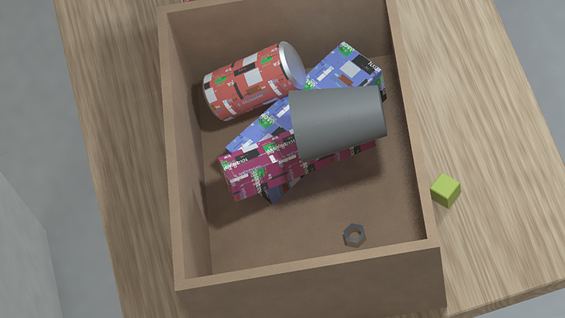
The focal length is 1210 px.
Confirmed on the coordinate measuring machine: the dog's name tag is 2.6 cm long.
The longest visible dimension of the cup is 11 cm.
